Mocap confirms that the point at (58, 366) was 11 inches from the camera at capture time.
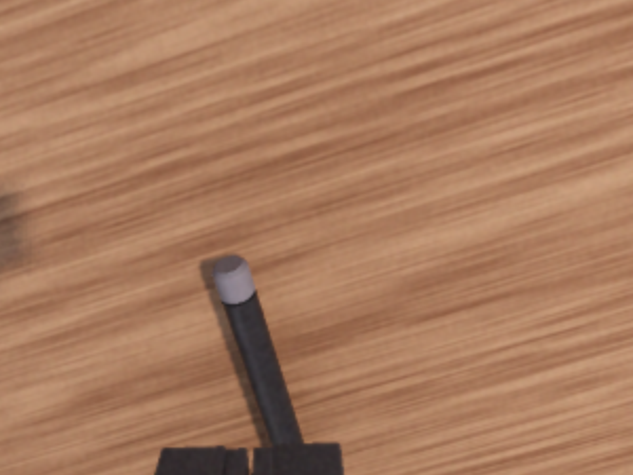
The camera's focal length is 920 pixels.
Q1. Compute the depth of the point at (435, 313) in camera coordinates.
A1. about 10.7 inches

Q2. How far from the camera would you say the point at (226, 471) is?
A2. about 5.2 inches

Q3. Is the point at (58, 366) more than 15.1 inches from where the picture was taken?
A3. no

